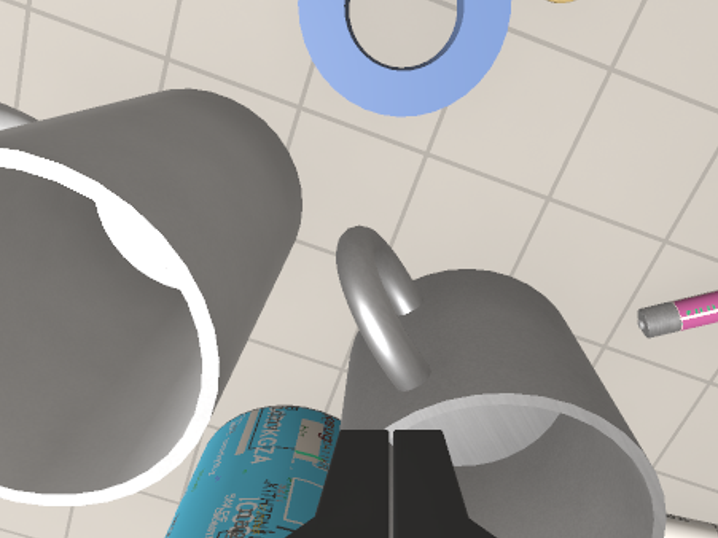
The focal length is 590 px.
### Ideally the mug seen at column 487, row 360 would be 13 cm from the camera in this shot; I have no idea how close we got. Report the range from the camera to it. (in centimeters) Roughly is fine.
15

